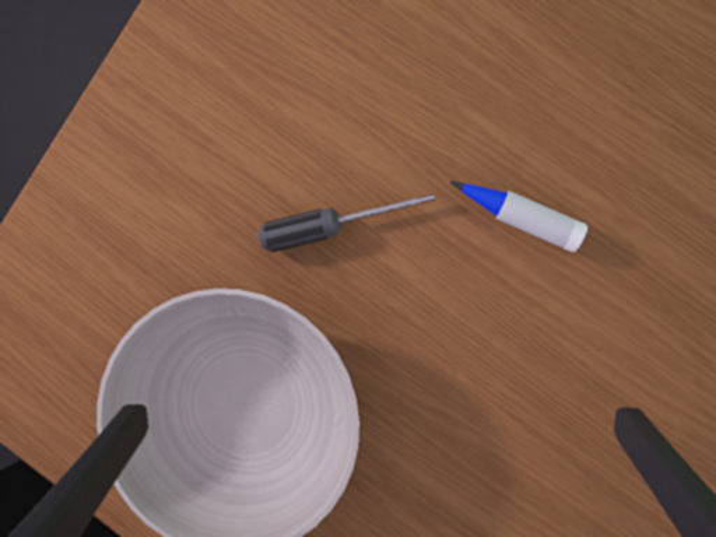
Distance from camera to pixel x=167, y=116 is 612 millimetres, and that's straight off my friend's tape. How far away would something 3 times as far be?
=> 1836 millimetres.
